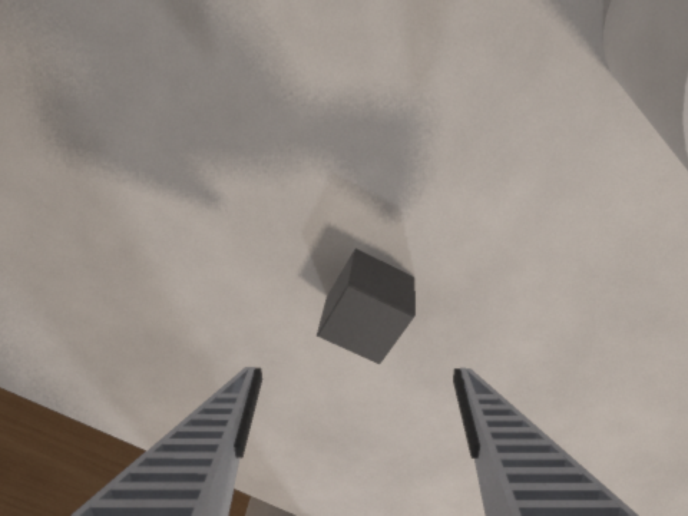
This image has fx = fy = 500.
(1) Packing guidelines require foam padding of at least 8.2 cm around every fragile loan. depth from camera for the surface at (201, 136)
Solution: 21.5 cm
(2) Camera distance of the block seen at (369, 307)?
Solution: 21 cm
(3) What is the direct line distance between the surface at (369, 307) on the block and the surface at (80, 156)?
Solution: 14.3 cm
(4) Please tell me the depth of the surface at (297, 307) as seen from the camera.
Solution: 25.4 cm
